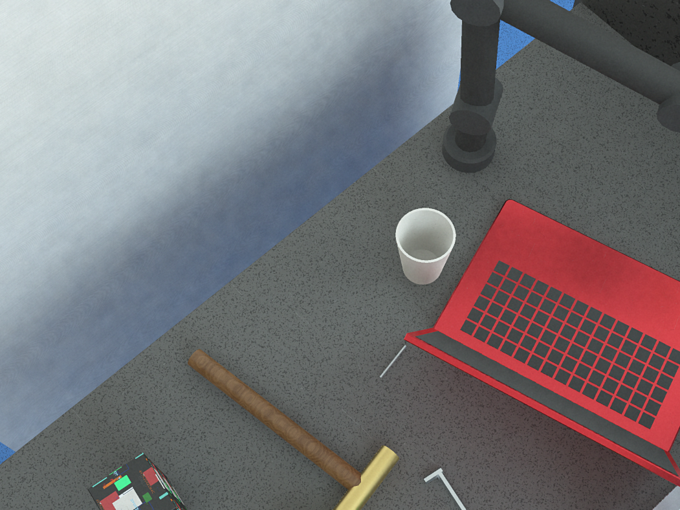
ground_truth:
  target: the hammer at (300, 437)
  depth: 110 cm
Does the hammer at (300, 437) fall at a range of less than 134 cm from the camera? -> Yes
